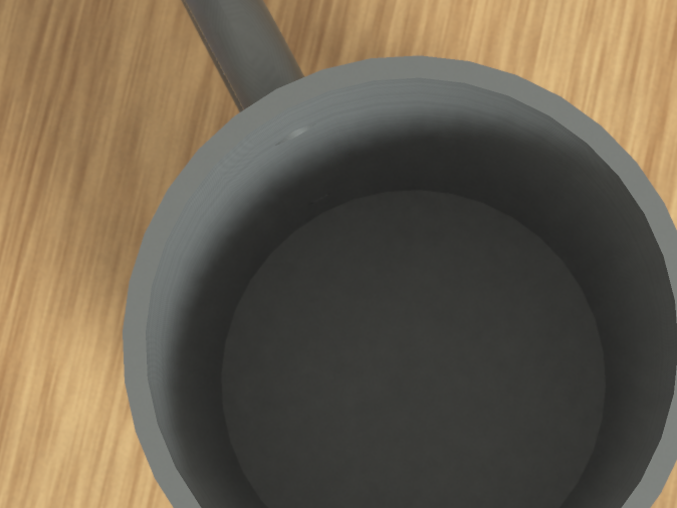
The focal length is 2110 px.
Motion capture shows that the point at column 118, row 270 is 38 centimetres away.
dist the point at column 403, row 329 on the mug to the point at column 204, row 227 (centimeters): 9
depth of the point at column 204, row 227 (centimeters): 30
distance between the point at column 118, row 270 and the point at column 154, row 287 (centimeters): 11
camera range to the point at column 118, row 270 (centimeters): 38
